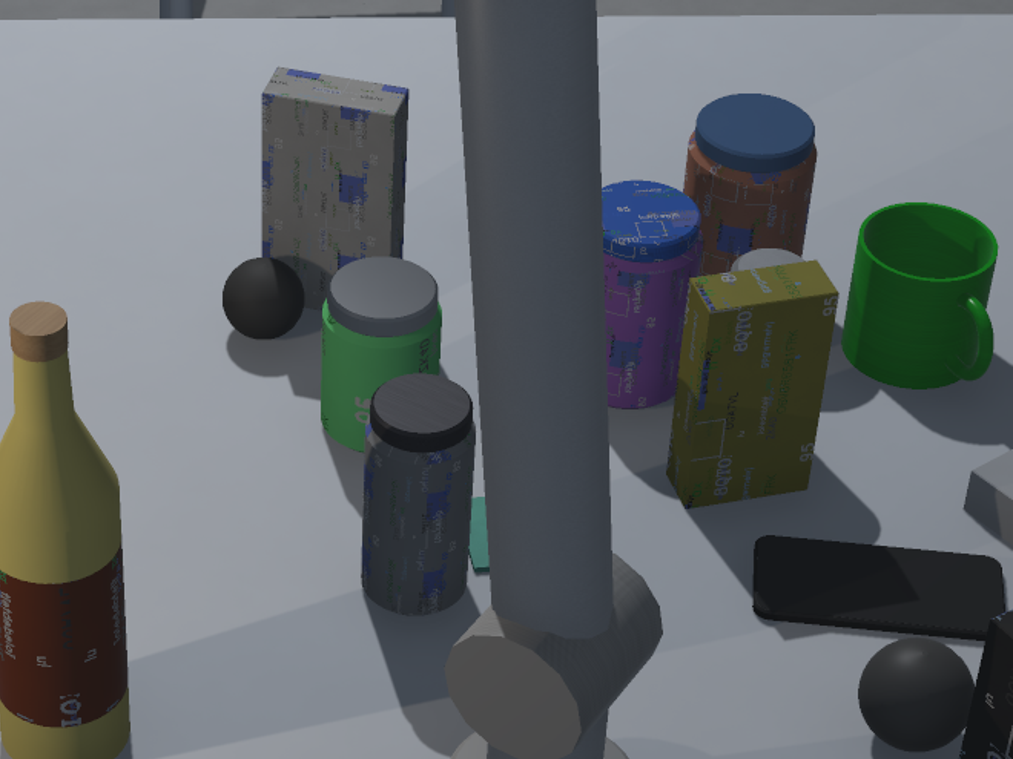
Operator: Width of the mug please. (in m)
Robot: I'd estimate 0.09 m.
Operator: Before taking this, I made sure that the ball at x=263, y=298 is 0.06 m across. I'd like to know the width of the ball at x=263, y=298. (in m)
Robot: 0.06 m wide.
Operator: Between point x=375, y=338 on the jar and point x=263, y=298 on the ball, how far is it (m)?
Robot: 0.15 m
